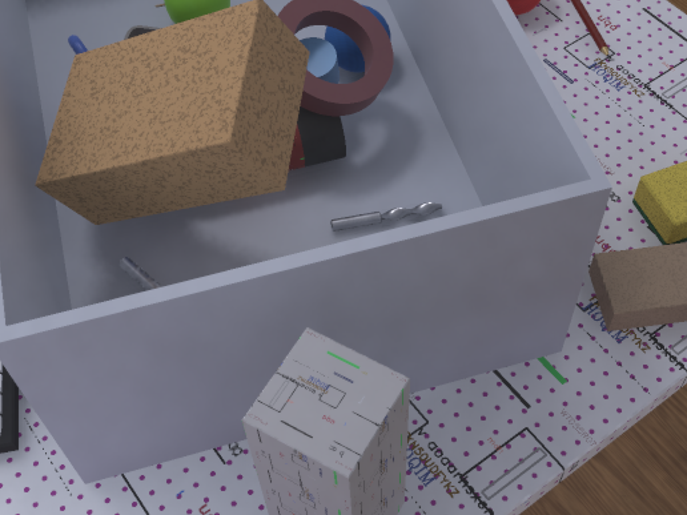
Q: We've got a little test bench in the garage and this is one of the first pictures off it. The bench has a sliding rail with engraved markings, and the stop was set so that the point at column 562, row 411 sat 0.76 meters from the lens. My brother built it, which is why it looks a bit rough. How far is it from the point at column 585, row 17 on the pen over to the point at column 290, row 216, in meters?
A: 0.387
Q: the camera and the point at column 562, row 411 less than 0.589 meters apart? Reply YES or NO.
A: NO.
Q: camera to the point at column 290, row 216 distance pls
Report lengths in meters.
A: 0.876
